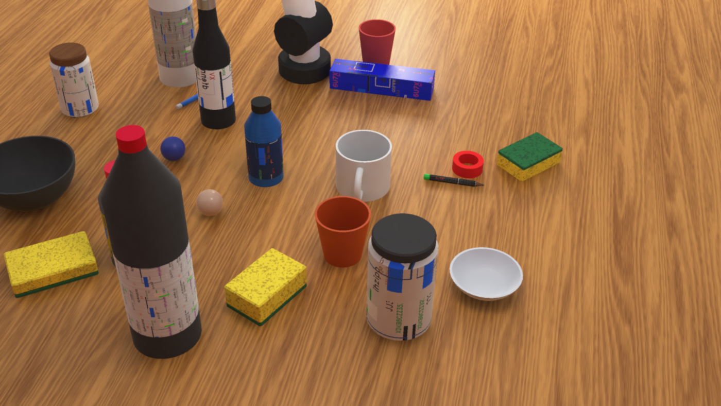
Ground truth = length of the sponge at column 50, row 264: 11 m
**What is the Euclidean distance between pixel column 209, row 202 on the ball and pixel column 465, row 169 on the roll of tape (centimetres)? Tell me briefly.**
40.4 centimetres

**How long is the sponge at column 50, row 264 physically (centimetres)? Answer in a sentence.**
Roughly 11 centimetres. The 11 m figure must have the wrong number or unit.

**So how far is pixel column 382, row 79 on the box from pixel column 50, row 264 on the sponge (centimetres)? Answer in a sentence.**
They're about 66.5 centimetres apart.

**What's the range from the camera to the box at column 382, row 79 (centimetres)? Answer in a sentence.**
Its depth is about 153.5 centimetres.

